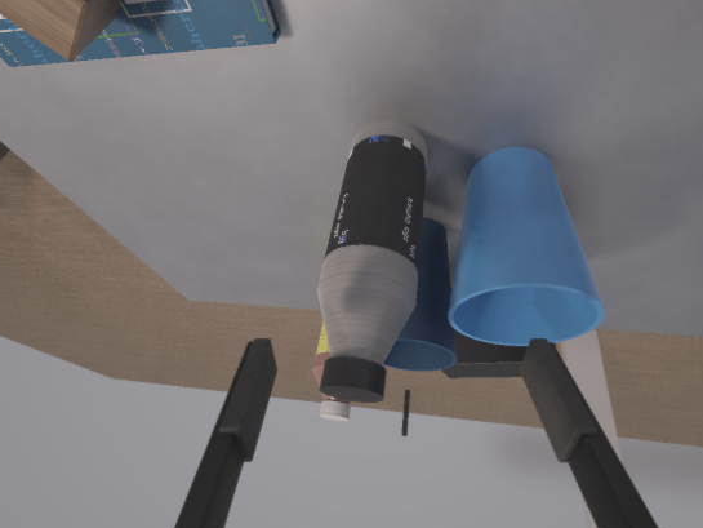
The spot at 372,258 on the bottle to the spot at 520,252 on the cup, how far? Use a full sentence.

The straight-line distance between the spot at 372,258 on the bottle and the spot at 520,252 on the cup is 7.4 centimetres.

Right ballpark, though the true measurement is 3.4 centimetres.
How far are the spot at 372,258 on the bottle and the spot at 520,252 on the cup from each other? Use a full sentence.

Between the spot at 372,258 on the bottle and the spot at 520,252 on the cup, the distance is 3.4 centimetres.

